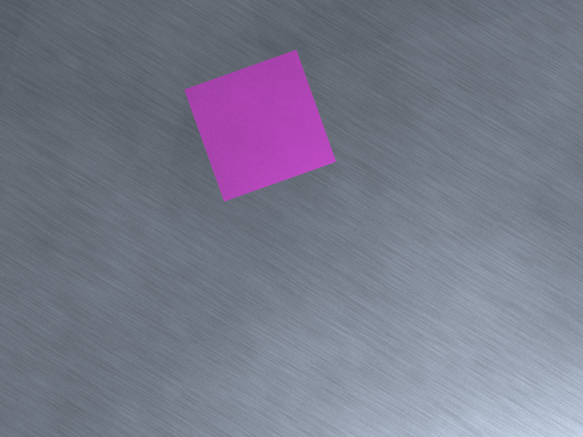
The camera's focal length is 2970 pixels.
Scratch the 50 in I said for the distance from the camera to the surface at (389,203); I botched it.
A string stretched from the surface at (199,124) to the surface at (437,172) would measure 4 in.
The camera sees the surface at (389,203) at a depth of 43 in.
